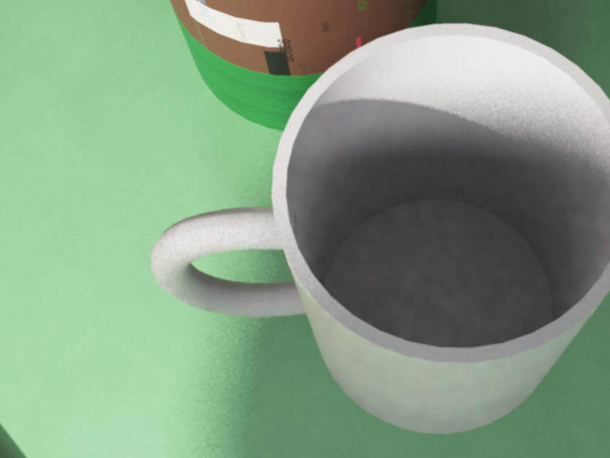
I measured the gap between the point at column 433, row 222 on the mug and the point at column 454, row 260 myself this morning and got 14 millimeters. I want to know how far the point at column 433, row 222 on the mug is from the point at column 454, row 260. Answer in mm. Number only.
14
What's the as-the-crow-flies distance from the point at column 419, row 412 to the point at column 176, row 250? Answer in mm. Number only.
79
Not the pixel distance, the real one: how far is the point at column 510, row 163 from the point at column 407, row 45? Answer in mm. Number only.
62
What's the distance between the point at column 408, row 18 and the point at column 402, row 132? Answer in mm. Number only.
44
